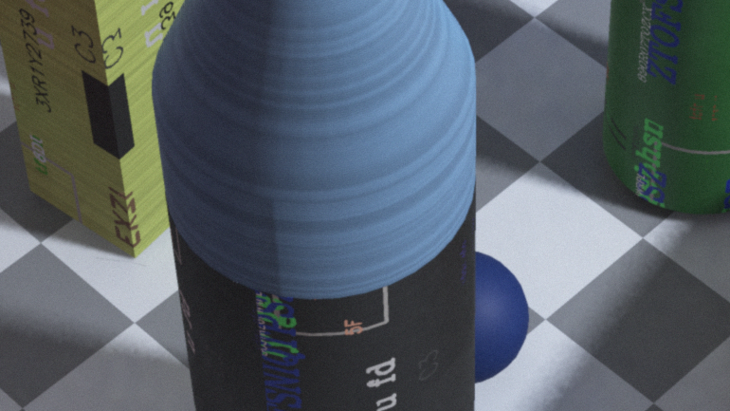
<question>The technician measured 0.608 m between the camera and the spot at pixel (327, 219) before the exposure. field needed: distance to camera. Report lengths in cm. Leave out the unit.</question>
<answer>60.8</answer>
